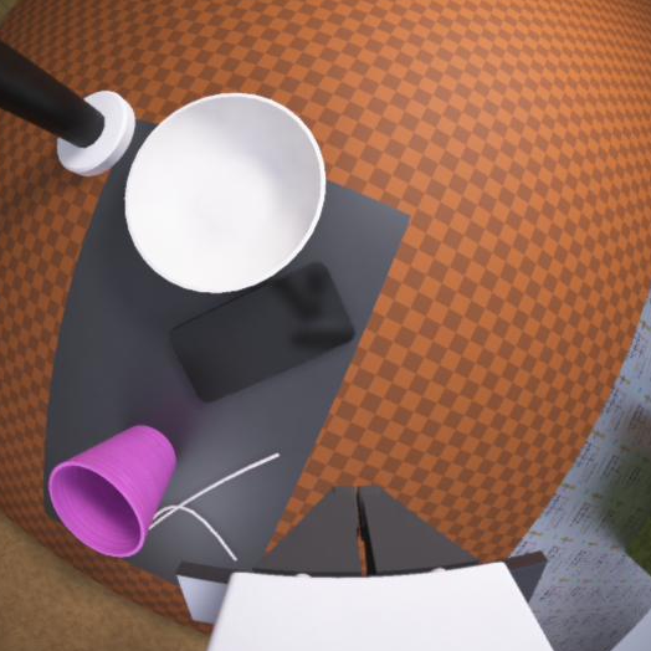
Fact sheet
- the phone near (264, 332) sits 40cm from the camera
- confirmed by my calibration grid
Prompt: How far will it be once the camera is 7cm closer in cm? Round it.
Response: 33cm

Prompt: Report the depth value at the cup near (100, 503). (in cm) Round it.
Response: 34cm

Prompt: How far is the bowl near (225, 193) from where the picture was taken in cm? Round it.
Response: 38cm

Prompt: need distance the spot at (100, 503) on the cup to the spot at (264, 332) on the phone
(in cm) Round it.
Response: 30cm

